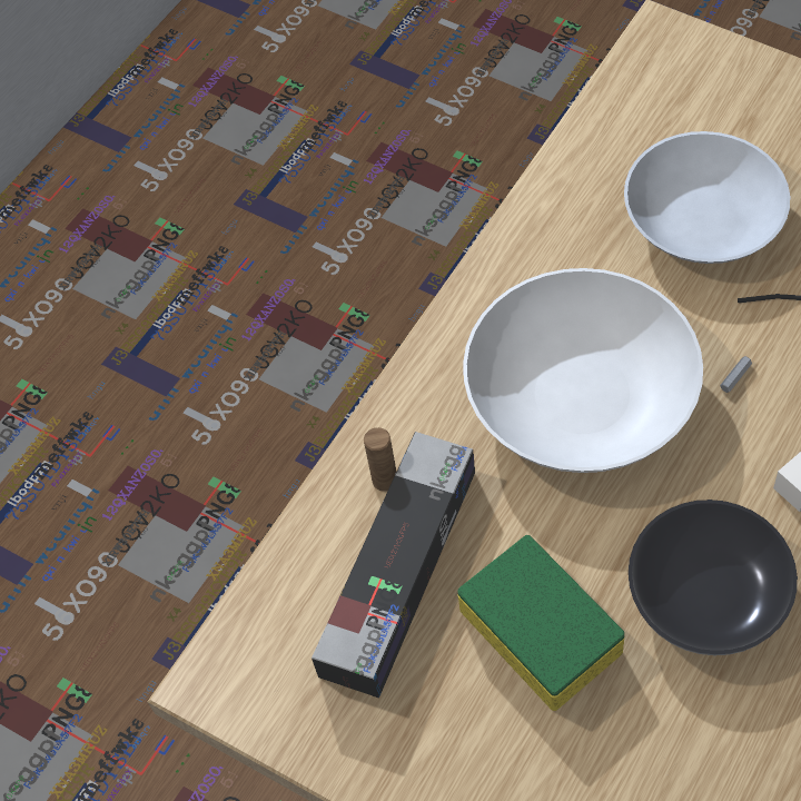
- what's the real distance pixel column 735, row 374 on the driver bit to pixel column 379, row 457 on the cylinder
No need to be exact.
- 12 inches.
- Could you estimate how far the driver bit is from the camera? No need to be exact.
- 49 inches.
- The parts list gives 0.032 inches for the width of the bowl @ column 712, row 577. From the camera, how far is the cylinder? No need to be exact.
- 45 inches.
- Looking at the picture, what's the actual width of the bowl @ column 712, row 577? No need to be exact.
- 0.032 inches can't be right. It looks like about 5 inches.
